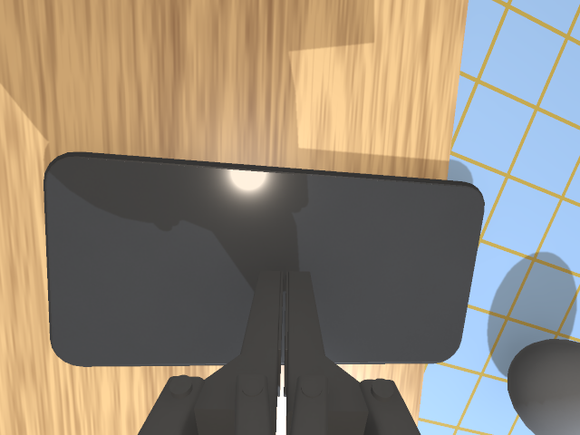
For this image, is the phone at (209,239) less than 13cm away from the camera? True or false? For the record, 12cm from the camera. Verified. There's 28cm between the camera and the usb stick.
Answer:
True.
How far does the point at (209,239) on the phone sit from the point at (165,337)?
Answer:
4cm
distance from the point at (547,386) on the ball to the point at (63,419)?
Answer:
I get 19cm.
